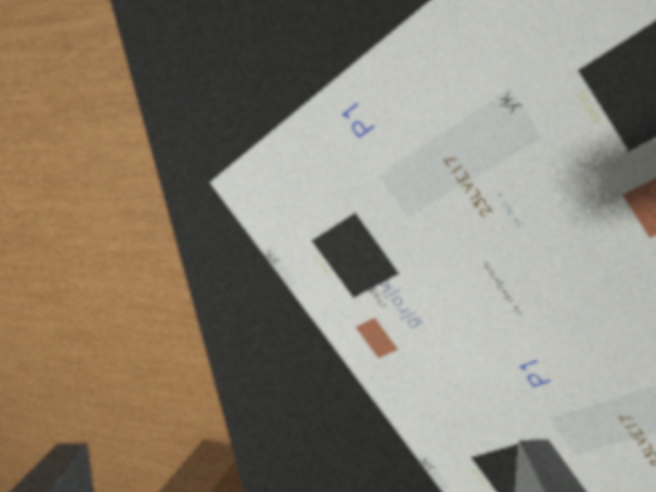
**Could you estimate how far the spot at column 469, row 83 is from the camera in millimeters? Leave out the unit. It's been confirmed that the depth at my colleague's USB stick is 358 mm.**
132

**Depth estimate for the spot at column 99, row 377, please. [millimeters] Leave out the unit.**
1691

